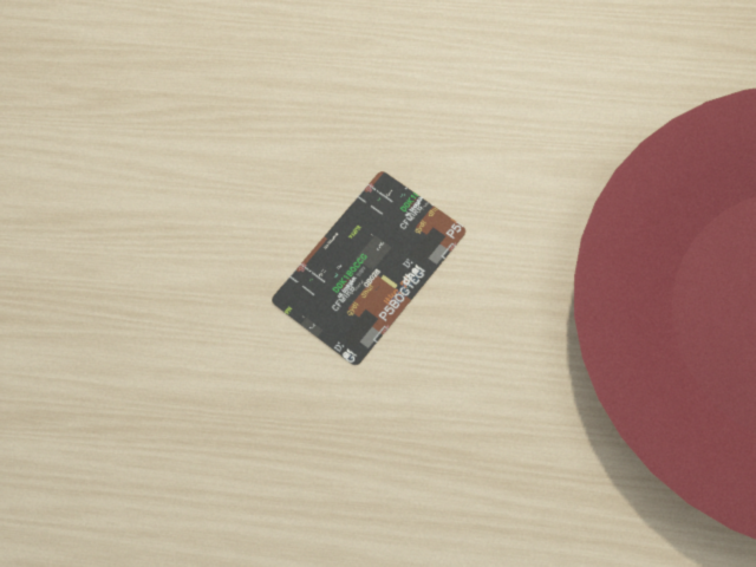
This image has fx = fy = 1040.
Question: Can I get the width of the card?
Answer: 5.3 centimeters.

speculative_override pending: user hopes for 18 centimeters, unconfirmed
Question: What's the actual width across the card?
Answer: 5.3 centimeters.

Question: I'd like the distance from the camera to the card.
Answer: 49.6 centimeters.

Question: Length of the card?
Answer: 8.5 centimeters.

